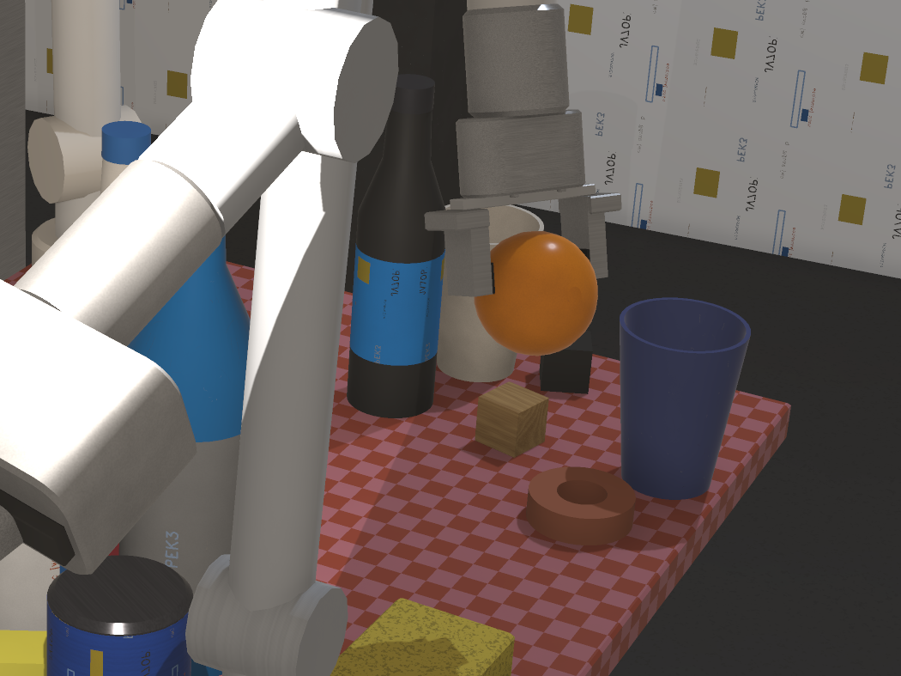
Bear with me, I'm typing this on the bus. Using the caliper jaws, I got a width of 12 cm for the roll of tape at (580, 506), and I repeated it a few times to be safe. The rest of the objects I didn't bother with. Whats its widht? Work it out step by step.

Physical size = 12.0 cm, as given
Answer: 12.0 cm
